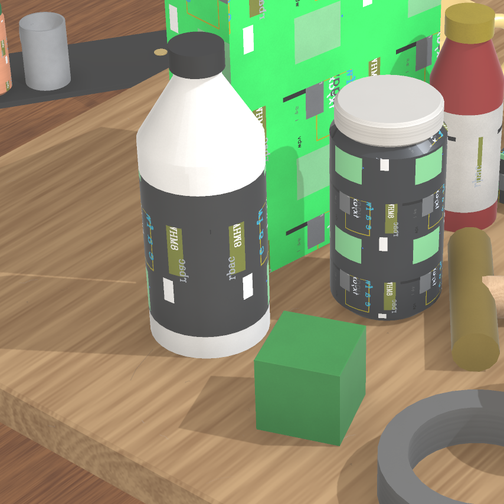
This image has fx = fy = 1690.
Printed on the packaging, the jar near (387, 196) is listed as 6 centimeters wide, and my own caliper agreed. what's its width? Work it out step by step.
True span ≈ 6.0 cm (your figure)
There's nothing to calculate: the width is 6.0 cm.
